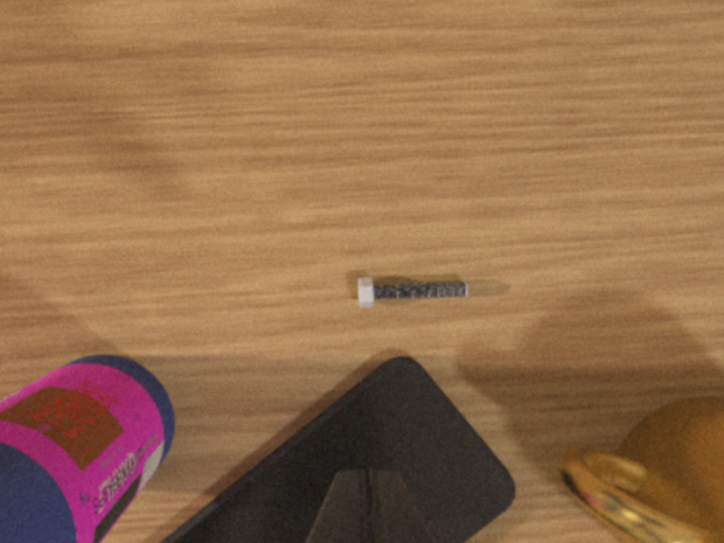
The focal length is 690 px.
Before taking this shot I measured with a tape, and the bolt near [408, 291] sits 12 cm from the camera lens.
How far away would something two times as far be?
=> 24 cm
